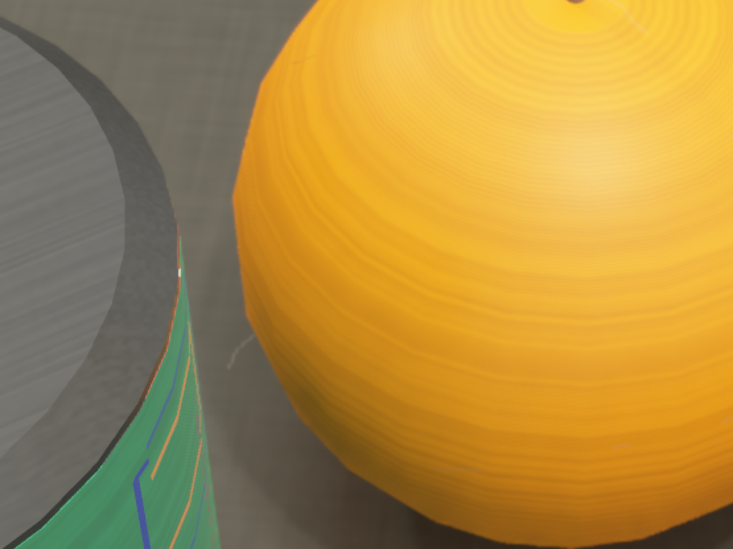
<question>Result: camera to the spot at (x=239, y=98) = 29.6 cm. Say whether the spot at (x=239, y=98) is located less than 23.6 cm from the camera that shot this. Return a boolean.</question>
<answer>False</answer>
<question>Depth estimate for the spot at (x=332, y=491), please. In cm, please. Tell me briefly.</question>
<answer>The depth is 25.6 cm.</answer>
